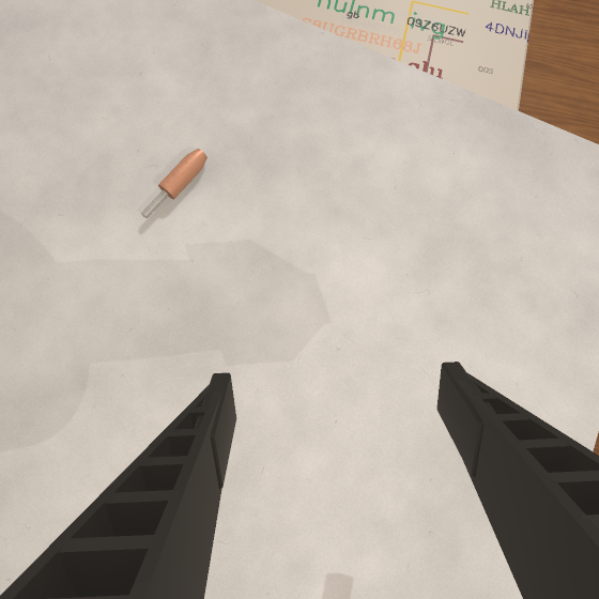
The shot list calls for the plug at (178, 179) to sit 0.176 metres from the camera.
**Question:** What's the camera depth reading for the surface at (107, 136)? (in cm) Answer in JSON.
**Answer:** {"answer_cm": 23}

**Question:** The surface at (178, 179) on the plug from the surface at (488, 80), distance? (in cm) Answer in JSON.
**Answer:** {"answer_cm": 19.9}

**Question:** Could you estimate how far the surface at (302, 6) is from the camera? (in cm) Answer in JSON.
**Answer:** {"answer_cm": 25.6}

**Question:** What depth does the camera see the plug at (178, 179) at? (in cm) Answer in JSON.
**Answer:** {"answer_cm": 21.4}

